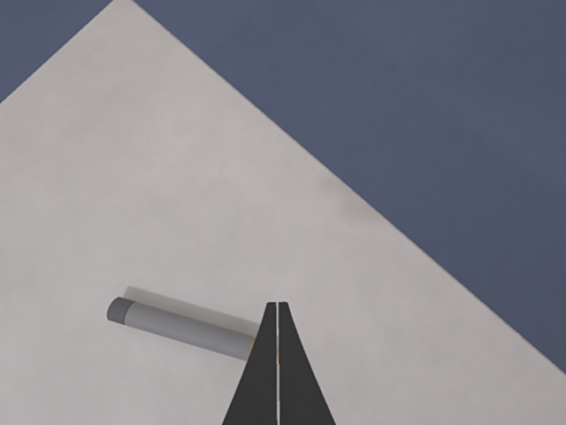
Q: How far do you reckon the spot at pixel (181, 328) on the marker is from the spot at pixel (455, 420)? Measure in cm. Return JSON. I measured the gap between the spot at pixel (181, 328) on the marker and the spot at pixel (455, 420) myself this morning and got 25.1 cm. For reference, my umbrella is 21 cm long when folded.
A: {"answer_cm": 25.1}
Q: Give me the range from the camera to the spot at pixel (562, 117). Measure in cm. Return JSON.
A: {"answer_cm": 115.3}
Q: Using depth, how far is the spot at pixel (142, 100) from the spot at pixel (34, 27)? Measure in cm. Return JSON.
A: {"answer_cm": 135.3}
